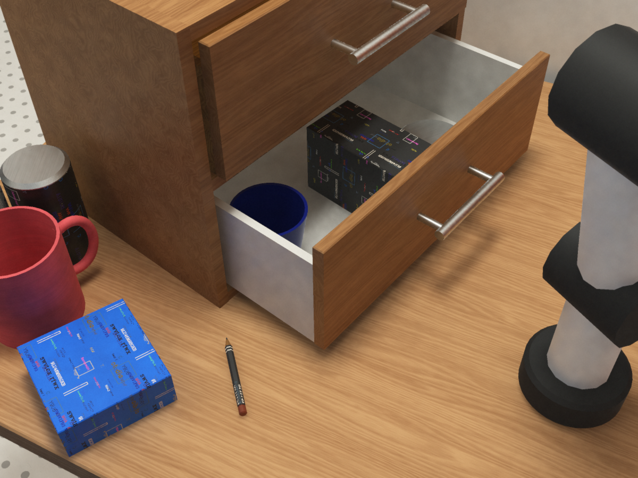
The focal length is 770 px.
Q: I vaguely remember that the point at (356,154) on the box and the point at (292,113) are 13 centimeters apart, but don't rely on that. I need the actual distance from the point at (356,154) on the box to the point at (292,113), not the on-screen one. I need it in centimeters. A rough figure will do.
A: 11 centimeters
